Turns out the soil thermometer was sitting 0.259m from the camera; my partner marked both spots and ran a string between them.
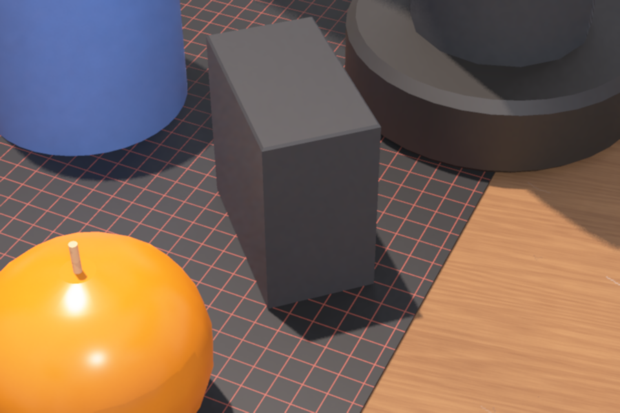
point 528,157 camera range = 0.451m
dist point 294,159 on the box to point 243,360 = 0.072m
